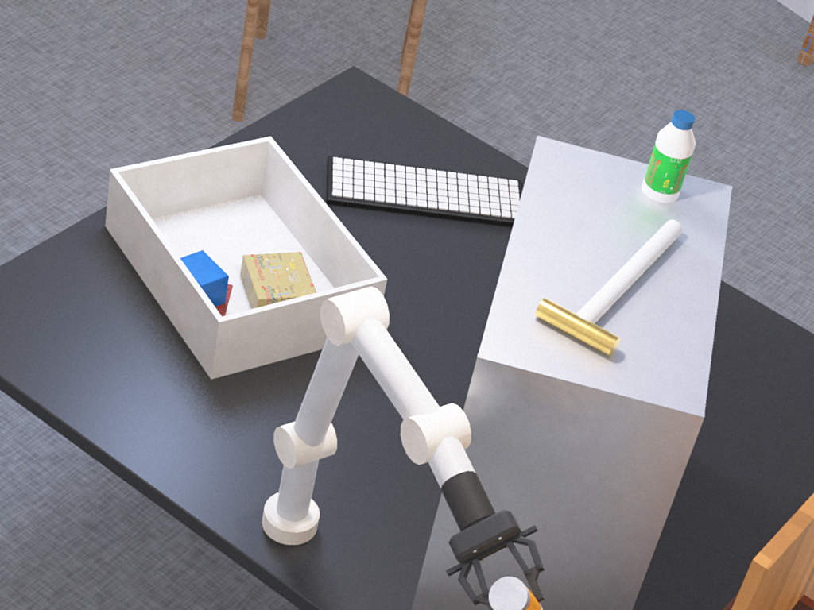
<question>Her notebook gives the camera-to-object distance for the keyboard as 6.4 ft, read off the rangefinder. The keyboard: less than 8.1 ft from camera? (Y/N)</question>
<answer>Y</answer>
